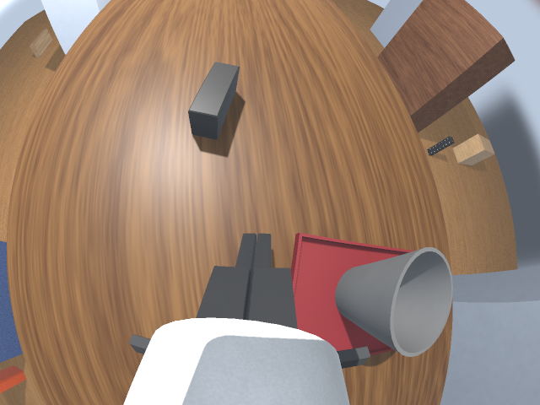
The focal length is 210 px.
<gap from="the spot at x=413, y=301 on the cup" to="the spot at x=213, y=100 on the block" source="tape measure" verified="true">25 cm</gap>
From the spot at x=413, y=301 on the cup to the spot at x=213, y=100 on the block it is 25 cm.
